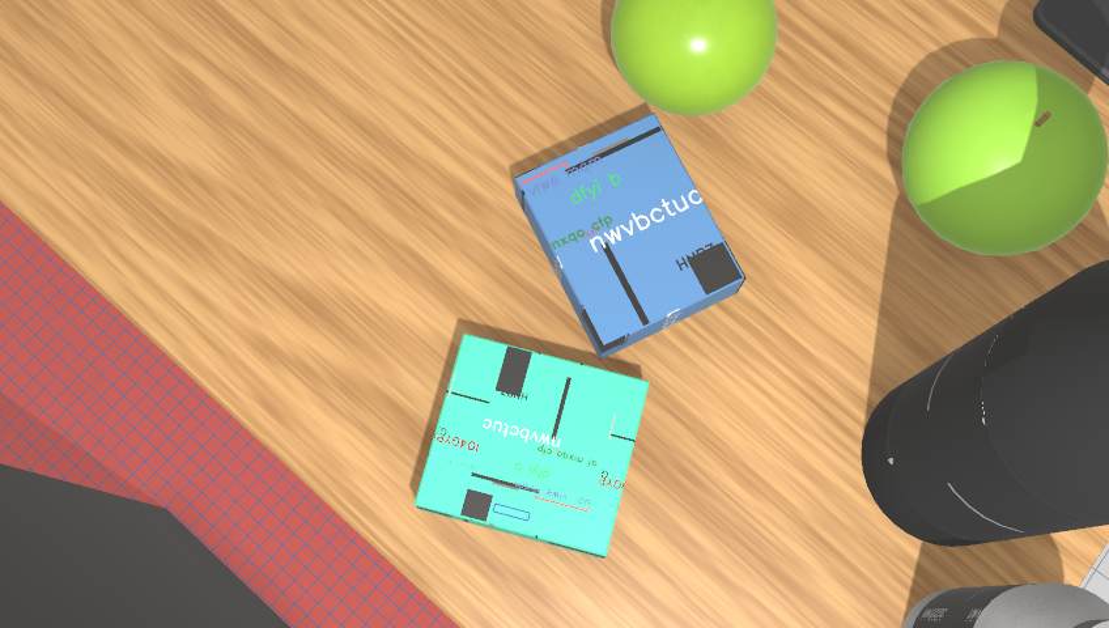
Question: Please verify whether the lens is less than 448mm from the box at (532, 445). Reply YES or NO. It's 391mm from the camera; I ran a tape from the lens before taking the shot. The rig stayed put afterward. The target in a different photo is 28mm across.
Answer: YES

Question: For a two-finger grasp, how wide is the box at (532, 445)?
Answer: 63mm

